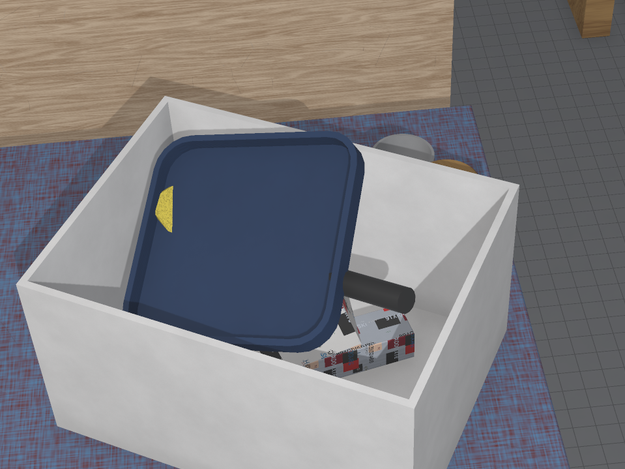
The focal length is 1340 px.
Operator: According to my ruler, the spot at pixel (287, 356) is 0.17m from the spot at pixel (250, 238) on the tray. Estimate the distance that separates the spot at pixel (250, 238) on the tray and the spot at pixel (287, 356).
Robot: 0.17m.
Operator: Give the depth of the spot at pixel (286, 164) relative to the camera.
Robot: 1.76m.
